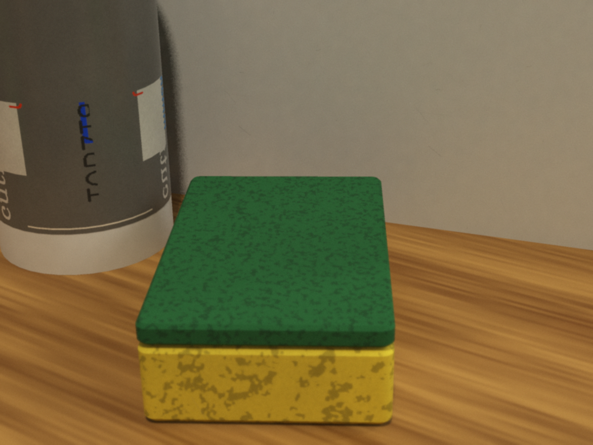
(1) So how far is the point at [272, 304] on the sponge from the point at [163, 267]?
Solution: Roughly 1.4 inches.
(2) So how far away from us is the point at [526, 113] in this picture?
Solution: Roughly 12.4 inches.
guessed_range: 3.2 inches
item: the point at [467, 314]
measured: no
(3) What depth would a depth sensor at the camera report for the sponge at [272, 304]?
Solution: Roughly 9.2 inches.
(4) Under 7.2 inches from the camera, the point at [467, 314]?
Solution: Nope.
